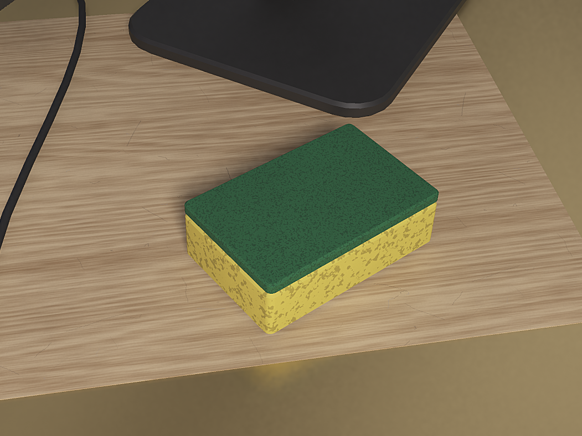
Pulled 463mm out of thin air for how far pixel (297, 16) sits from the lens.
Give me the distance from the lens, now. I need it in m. 0.603 m.
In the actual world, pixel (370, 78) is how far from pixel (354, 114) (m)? 0.028 m.
